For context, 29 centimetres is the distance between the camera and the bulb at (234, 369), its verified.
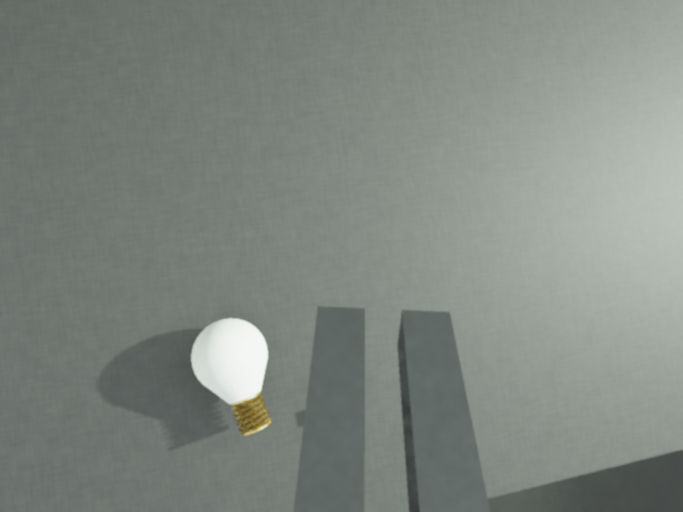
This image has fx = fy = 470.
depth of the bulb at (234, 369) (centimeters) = 29
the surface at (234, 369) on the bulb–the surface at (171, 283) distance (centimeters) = 9
